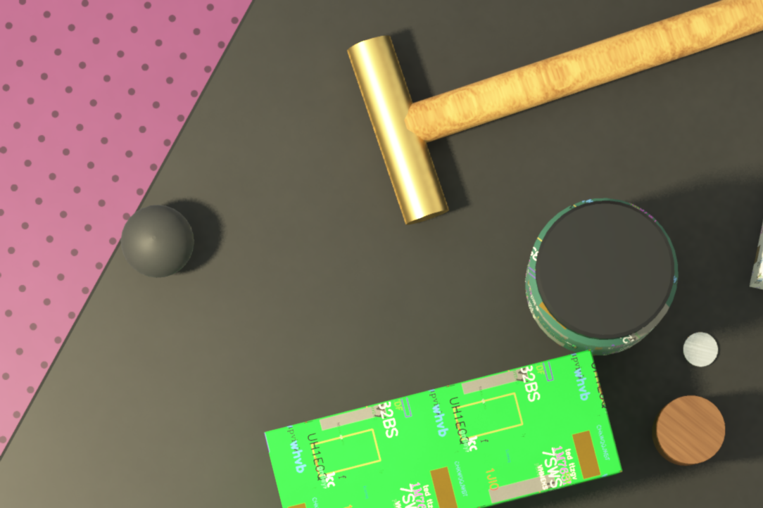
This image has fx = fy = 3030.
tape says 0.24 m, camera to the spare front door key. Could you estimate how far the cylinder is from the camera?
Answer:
1.8 m
